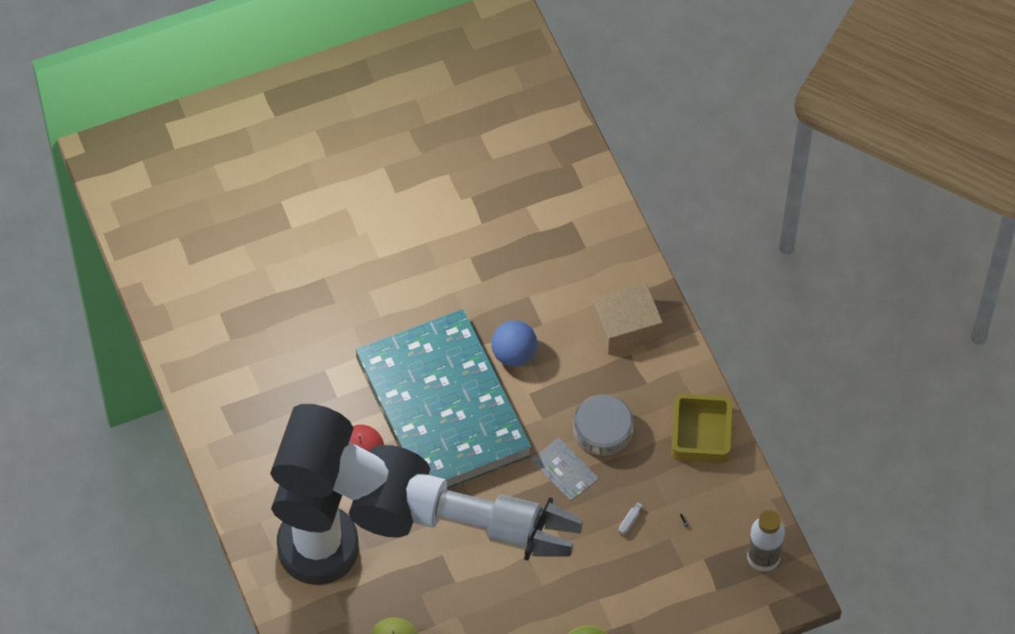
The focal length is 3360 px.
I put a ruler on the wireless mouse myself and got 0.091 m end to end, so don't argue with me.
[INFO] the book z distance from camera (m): 4.8
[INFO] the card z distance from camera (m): 4.8
